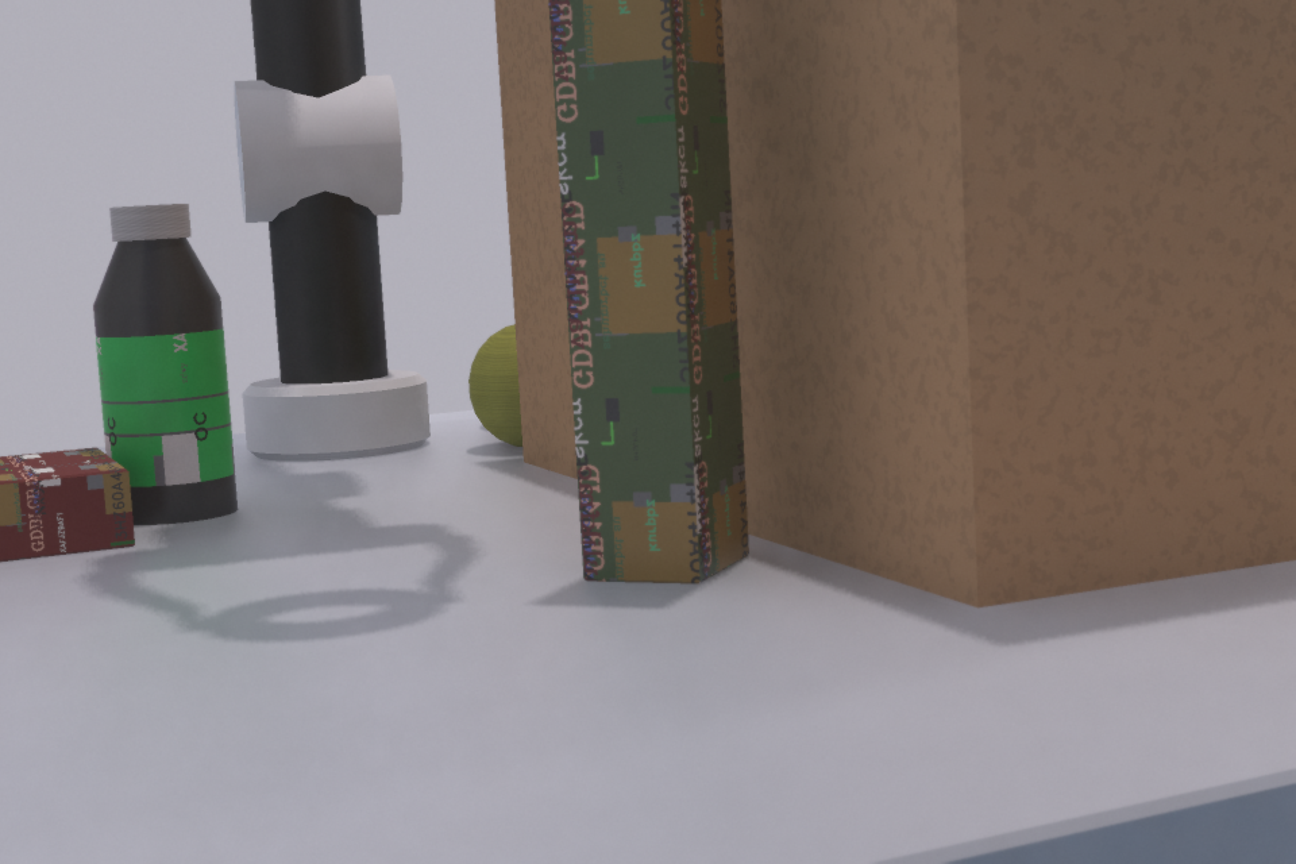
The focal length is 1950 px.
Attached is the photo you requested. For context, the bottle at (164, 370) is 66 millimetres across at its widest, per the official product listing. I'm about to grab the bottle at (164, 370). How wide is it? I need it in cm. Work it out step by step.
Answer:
Actual size = 6.6 cm (from the question)
Answer: 6.6 cm
